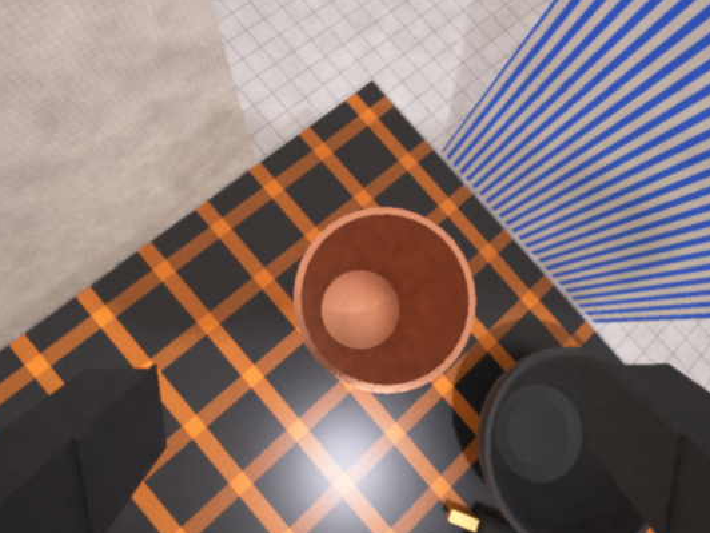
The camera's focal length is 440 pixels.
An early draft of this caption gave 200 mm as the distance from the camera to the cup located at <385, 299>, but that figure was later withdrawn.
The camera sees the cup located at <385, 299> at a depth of 275 mm.
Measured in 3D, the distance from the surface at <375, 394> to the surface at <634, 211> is 606 mm.
